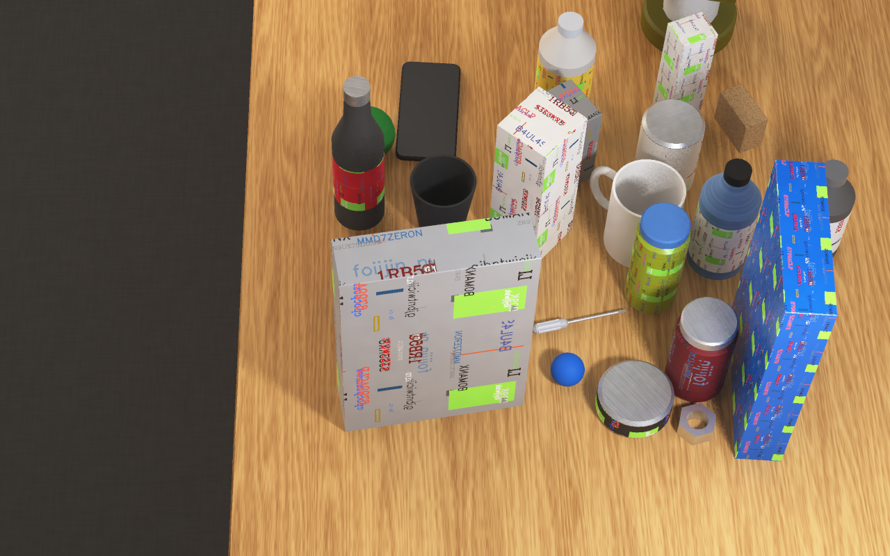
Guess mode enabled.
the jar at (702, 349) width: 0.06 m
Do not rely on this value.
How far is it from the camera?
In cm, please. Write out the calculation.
Real size ≈ 6.6 cm
Edge pixels: (672, 340), (731, 358)
Size in pixels = √((731 - 672)² + (358 - 340)²) = 62 px
Focal length ≈ 1800 px
Distance = focal length · real size / size in pixels = 1800 · 6.6 / 62 = 191.6 cm
